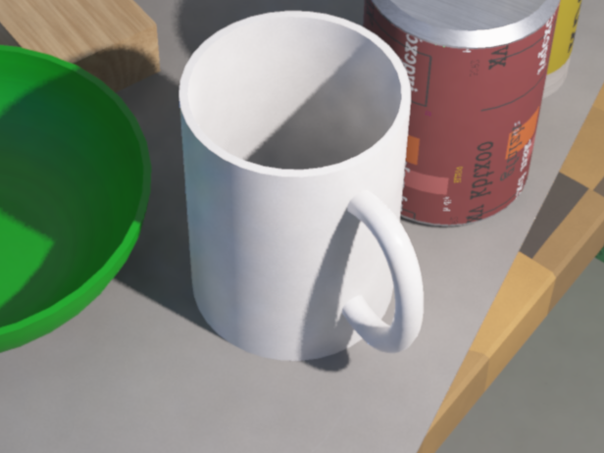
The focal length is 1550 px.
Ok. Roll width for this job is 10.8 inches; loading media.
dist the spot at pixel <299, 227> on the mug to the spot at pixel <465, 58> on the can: 3.6 inches.
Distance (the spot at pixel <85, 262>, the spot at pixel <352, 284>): 4.5 inches.
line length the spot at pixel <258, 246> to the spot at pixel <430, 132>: 3.6 inches.
